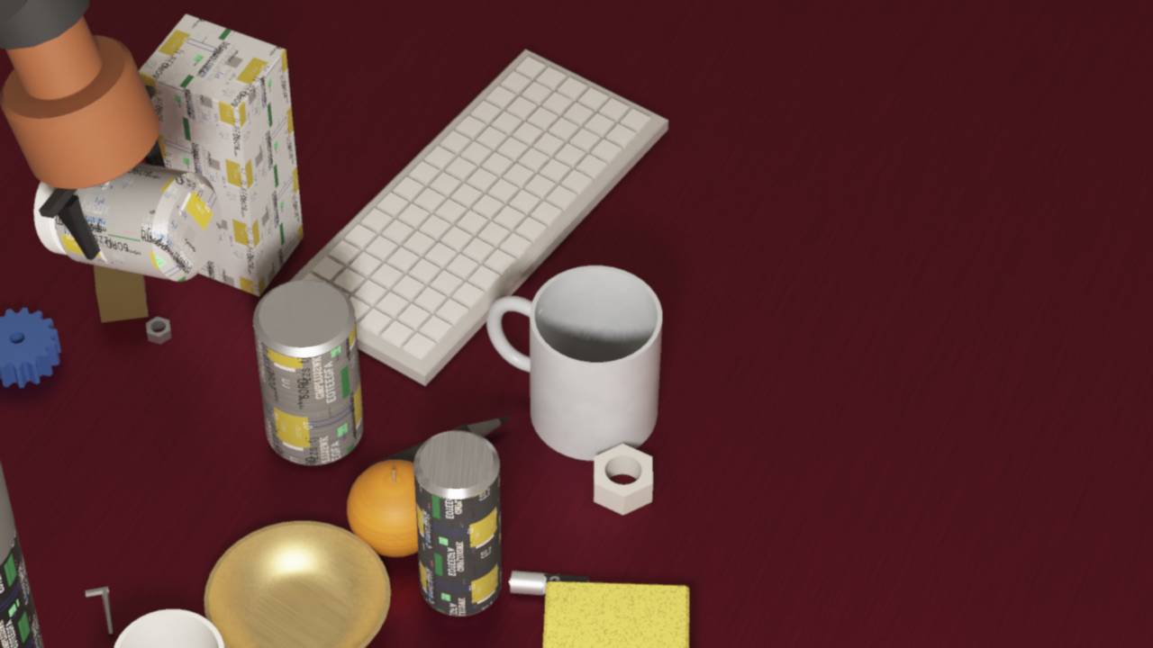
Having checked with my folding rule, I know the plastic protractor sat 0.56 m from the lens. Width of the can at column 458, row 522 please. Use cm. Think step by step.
Distance ≈ 179.3 cm
Opposite edges: (417, 524), (500, 522)
Apparent span = √((500 − 417)² + (524 − 522)²) = 83 px
Focal length ≈ 2880 px
Physical span = distance × apparent span ÷ focal length = 179.3 × 83 ÷ 2880 = 5.2 cm
